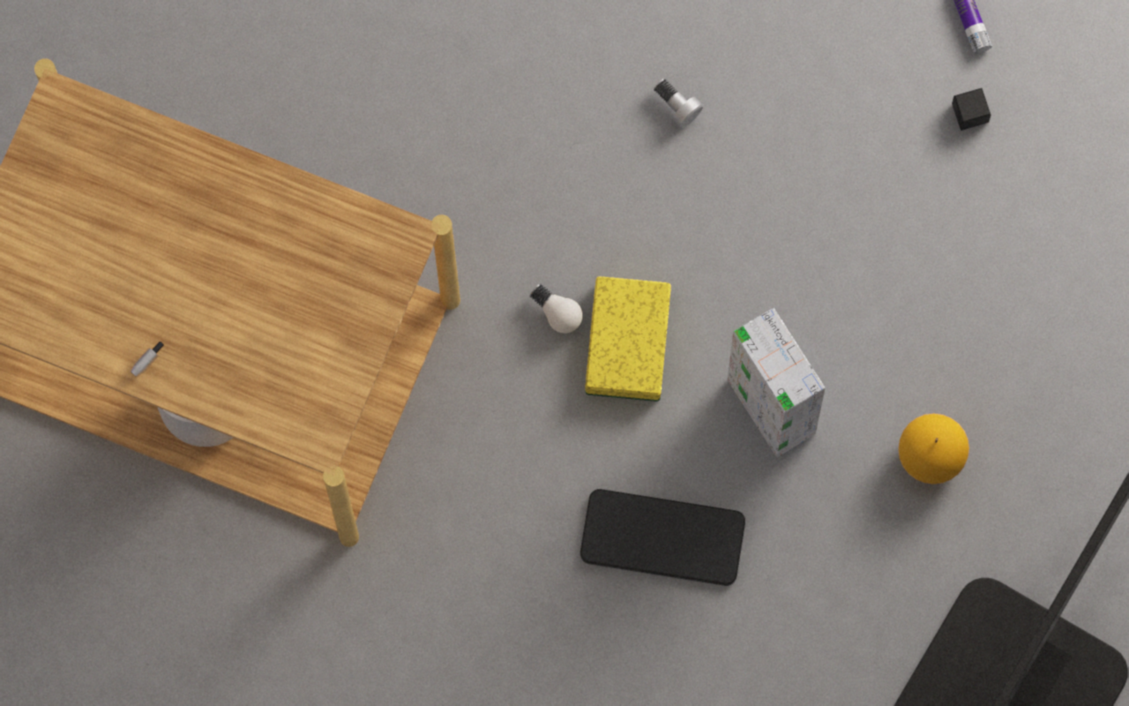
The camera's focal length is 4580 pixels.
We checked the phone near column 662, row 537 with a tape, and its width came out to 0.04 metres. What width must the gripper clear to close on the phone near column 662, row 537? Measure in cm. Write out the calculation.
Actual size = 4.0 cm (from the question)
There's nothing to calculate: the width is 4.0 cm.
